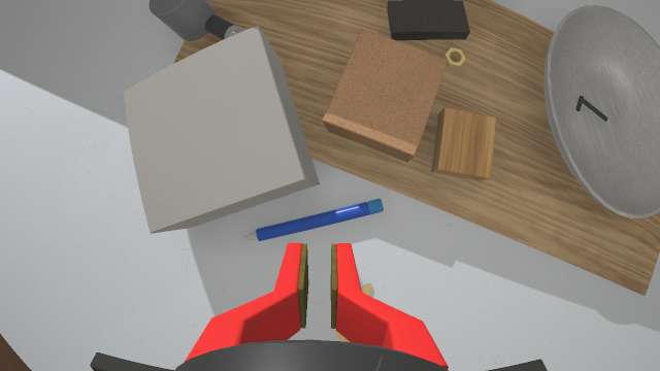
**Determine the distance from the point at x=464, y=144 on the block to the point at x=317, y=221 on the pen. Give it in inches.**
5

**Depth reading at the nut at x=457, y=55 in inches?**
10

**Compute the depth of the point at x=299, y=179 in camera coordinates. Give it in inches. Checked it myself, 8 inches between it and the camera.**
8

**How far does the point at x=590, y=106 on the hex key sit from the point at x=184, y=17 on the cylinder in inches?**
14.9

